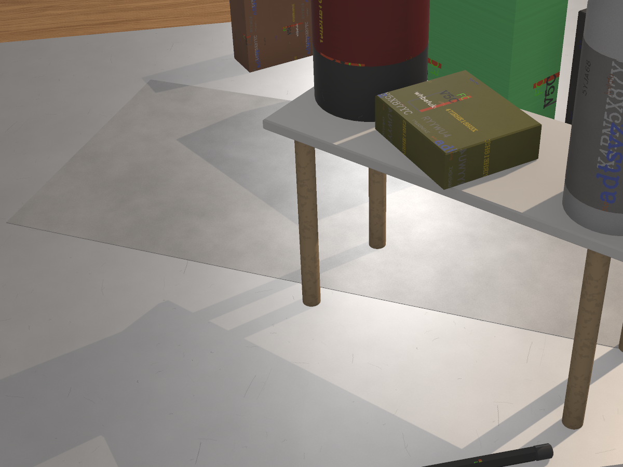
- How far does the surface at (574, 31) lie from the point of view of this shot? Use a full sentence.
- Measured from the camera, the surface at (574, 31) is 112.3 centimeters away.
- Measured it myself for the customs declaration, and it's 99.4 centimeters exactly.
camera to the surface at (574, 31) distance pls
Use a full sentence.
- The surface at (574, 31) sits 99.4 centimeters from the camera.
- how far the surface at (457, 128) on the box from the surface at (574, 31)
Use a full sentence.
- The 3D distance between the surface at (457, 128) on the box and the surface at (574, 31) comes to 48.9 centimeters.
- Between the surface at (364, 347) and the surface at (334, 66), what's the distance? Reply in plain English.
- Straight-line distance, the surface at (364, 347) to the surface at (334, 66): 17.4 centimeters.
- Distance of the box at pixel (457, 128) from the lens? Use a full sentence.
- The camera is separated from the box at pixel (457, 128) by 55.6 centimeters.
